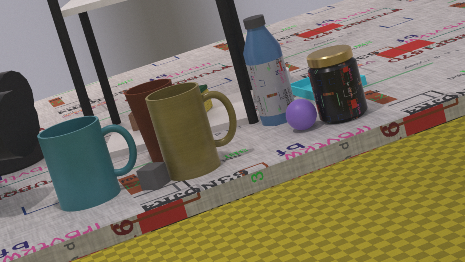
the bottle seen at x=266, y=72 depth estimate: 4.7ft.
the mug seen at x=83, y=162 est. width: 0.4ft.
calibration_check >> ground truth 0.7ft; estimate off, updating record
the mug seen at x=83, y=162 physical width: 0.7ft.
